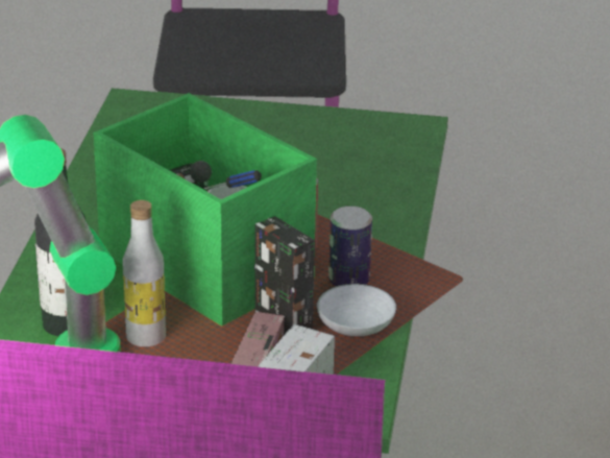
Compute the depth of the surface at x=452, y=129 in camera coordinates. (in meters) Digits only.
4.79
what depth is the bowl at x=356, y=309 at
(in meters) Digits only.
2.77
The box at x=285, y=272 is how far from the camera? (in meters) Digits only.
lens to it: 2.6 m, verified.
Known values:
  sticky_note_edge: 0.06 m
2.6
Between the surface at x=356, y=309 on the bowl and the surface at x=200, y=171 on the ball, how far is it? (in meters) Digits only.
0.33
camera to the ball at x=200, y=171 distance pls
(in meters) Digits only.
2.77
